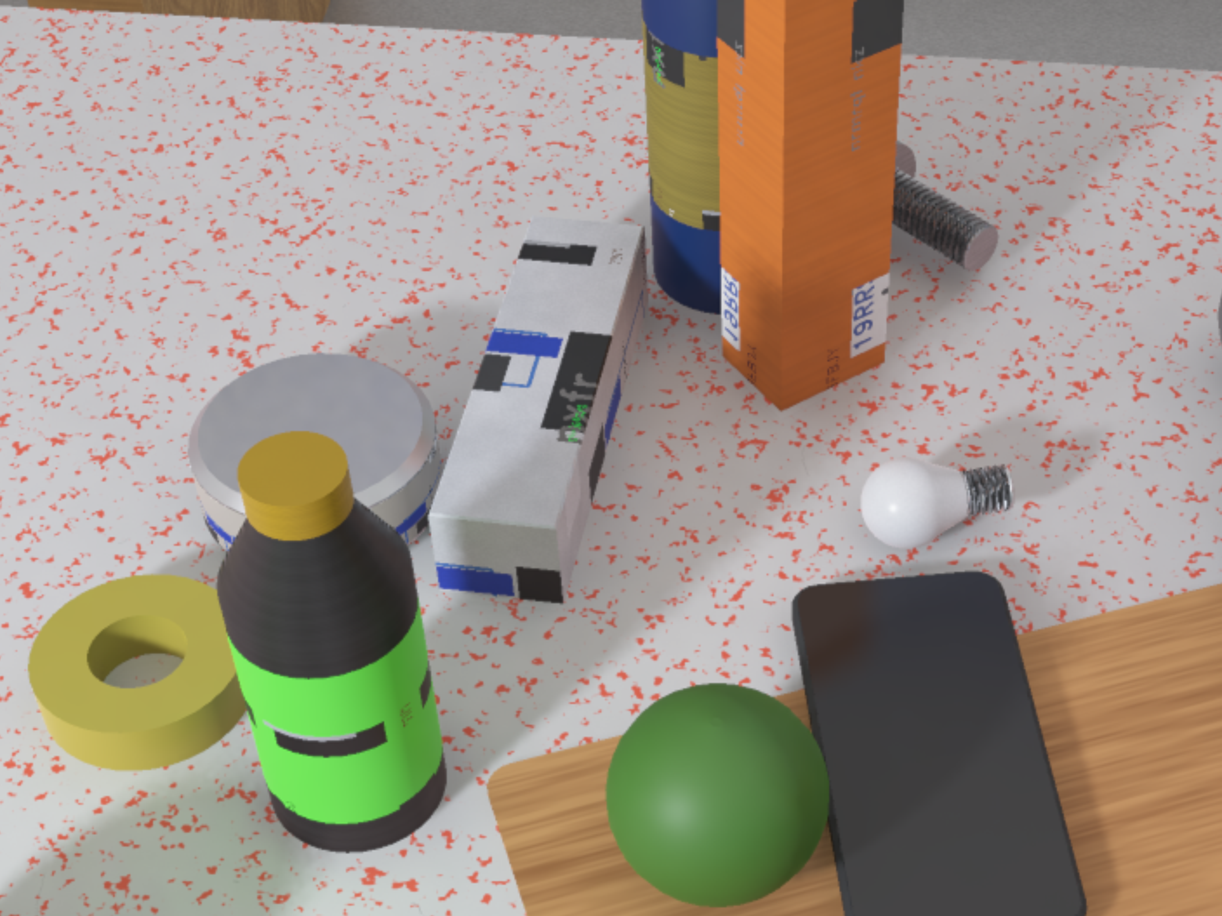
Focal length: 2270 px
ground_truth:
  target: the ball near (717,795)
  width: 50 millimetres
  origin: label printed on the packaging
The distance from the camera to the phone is 553 millimetres.
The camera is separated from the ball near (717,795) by 496 millimetres.
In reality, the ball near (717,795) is 50 millimetres wide.
